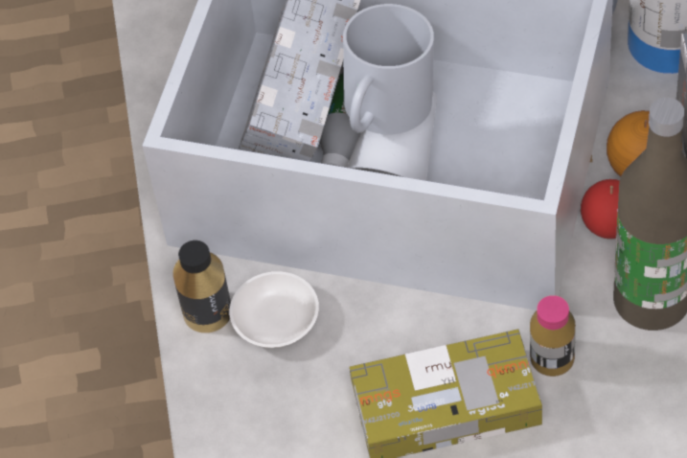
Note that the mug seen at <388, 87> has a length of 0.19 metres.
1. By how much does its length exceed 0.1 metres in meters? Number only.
0.09
